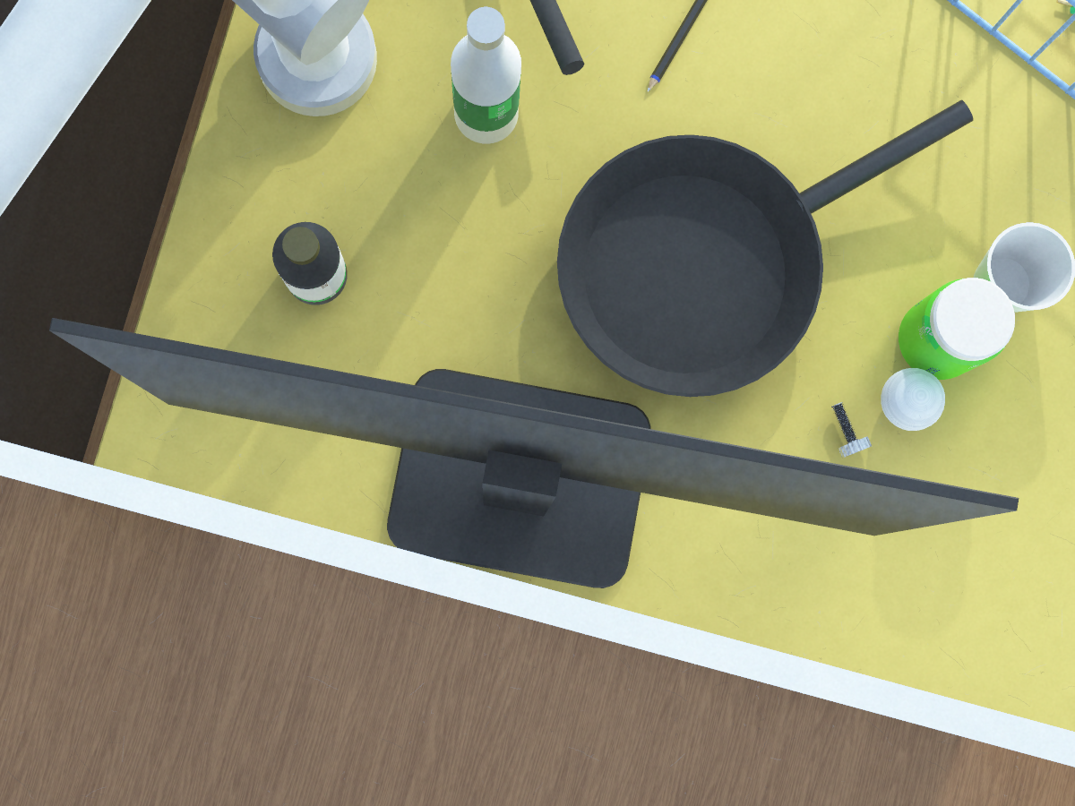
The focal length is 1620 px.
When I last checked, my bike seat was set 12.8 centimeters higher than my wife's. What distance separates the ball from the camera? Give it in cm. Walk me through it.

Real size ~ 5.5 cm
Endpoints: (881, 399), (944, 399)
Apparent size = 944 - 881 = 63 px
Depth = focal length * real size / apparent size = 1620 * 5.5 / 63 = 141.4 cm
